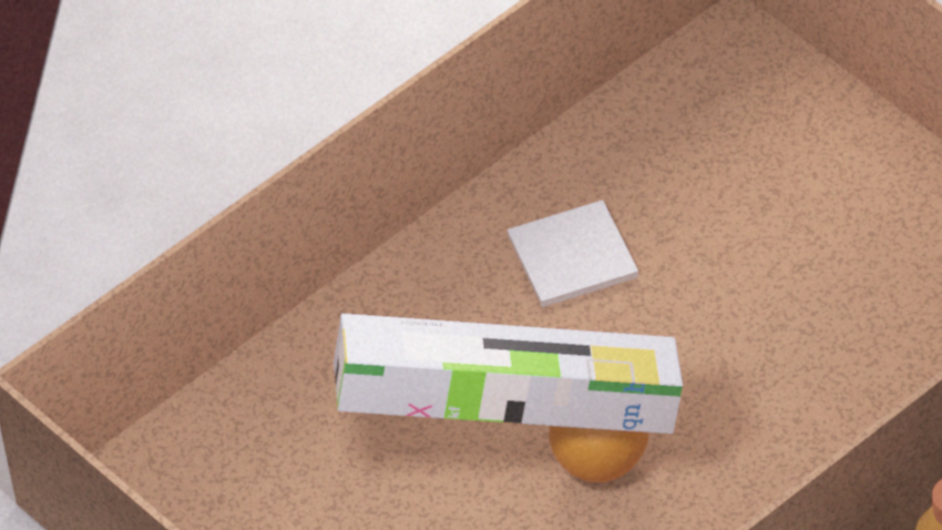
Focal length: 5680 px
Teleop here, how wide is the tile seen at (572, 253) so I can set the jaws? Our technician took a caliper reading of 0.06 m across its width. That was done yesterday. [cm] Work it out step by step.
Physical size = 6.0 cm (as stated)
No estimate is needed, so the answer is 6.0 cm.
